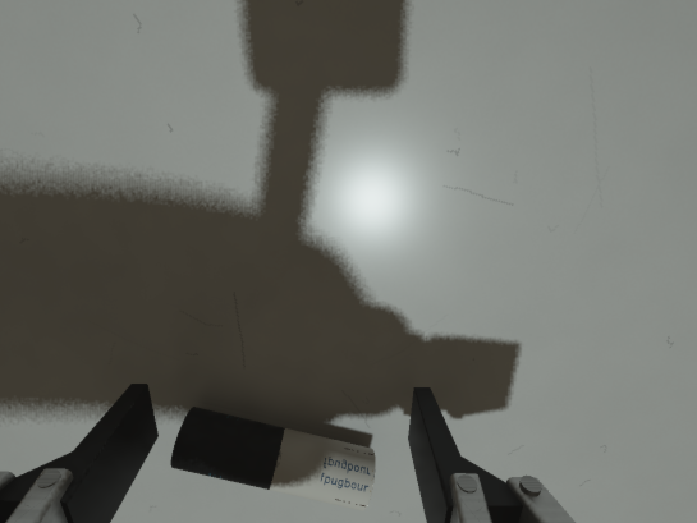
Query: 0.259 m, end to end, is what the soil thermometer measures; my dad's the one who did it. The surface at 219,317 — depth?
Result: about 0.132 m
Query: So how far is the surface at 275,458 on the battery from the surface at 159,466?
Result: about 0.062 m
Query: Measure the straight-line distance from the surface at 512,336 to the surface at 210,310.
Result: about 0.105 m
